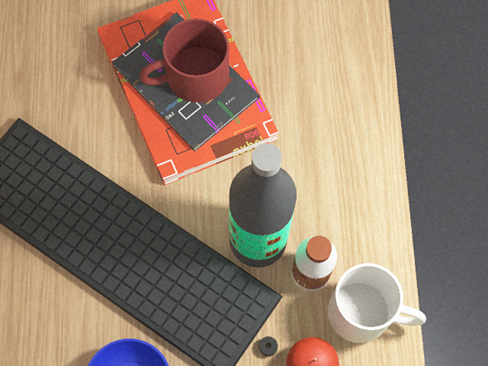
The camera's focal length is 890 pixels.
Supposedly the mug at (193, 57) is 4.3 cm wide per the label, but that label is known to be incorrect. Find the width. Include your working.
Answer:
Distance ≈ 117.1 cm
Opposite edges: (163, 46), (229, 73)
Span in pixels = √((229 − 163)² + (73 − 46)²) = 71 px
True span = distance × span in pixels ÷ focal length = 117.1 × 71 ÷ 890 = 9.3 cm
